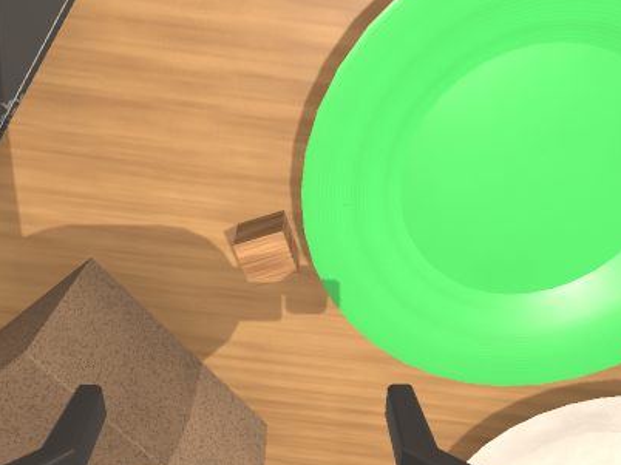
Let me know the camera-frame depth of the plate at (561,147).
The depth of the plate at (561,147) is 246mm.
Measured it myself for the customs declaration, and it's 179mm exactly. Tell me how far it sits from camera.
The scene depth at the plate at (561,147) is 179mm.
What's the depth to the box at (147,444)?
The camera sees the box at (147,444) at a depth of 166mm.
